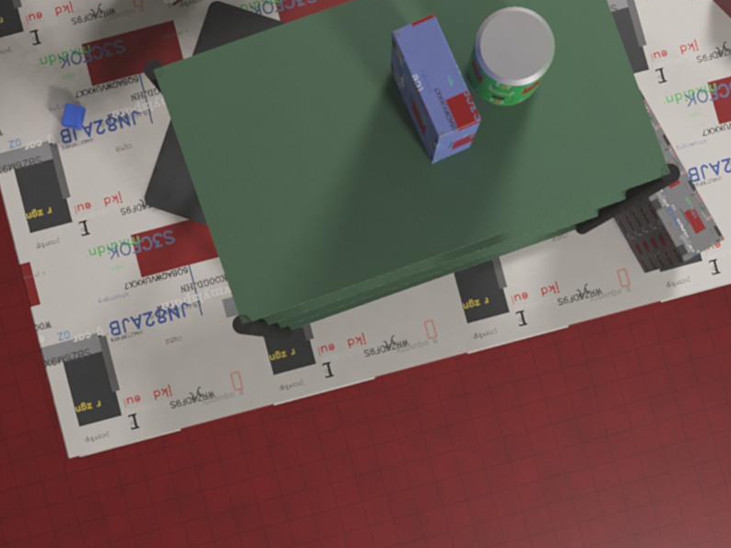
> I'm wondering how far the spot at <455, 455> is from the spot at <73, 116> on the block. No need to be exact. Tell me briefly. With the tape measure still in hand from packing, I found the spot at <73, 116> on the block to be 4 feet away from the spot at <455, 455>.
That's given as 4 feet.
